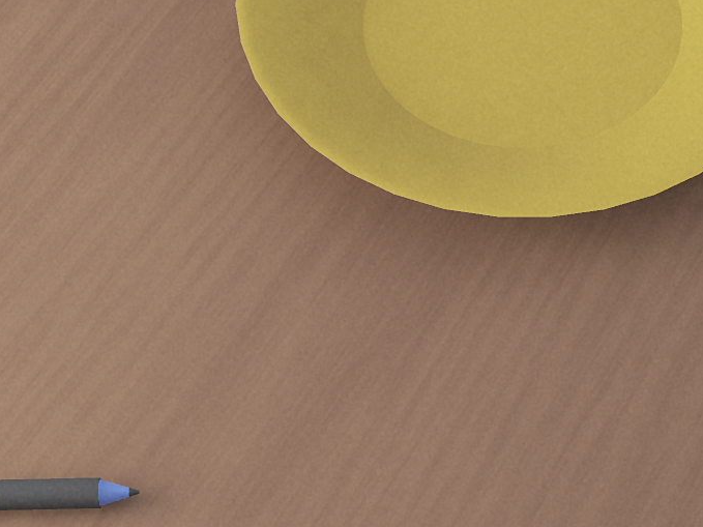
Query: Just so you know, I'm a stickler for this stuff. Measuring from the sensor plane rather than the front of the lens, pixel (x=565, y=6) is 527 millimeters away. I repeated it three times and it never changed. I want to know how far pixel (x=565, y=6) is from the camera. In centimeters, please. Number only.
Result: 52.7
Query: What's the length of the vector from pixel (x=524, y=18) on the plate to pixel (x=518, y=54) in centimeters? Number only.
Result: 1.1
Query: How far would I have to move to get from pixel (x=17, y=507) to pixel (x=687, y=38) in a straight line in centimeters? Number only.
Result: 18
